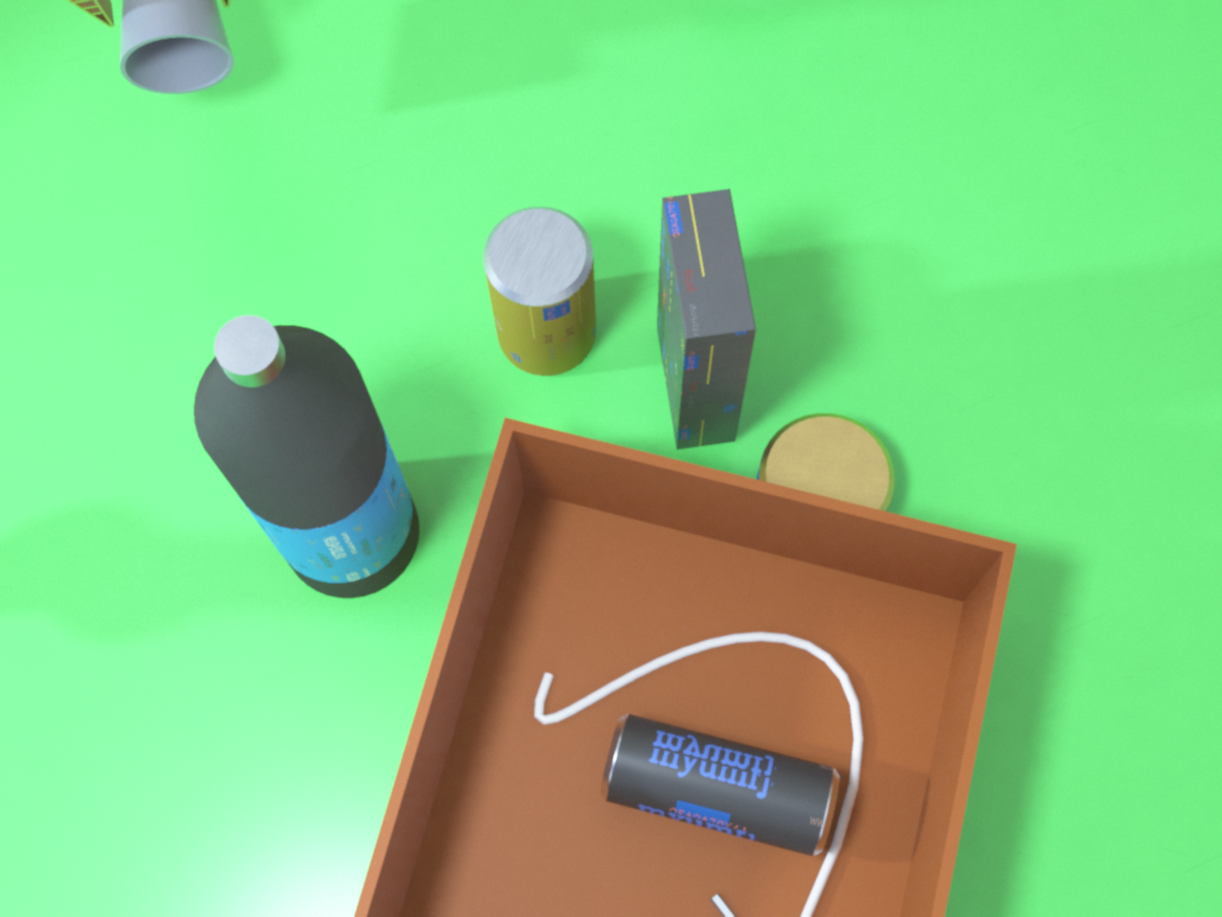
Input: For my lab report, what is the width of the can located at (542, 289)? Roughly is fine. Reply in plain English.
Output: 6 centimetres wide.
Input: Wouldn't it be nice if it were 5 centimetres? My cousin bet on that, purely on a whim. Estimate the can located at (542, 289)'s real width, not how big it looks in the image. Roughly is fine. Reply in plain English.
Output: 6 centimetres, roughly.
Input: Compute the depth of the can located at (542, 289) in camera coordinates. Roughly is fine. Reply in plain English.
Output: Close to 99 centimetres.
